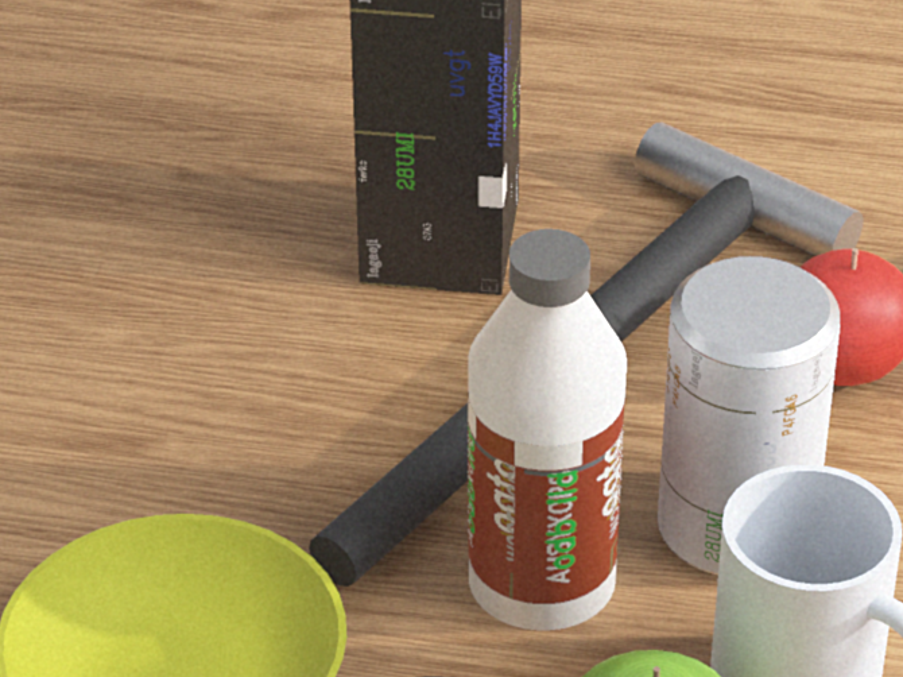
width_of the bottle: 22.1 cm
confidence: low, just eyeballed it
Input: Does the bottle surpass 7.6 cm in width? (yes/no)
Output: No
